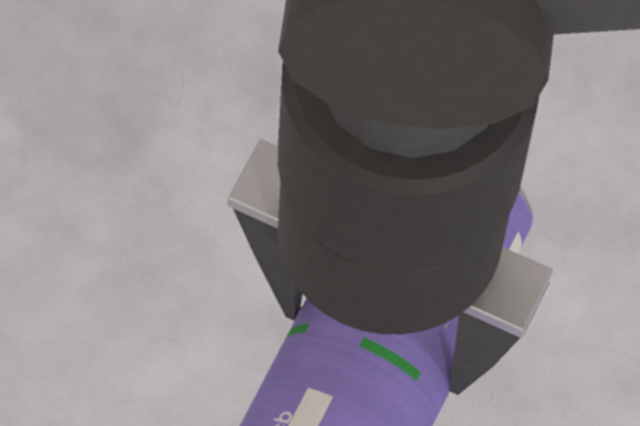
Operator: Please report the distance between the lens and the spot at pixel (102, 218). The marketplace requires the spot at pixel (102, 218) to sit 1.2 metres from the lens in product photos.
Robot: Looks like 1.382 metres.
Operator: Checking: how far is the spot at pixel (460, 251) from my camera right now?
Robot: Estimated at 0.873 metres.
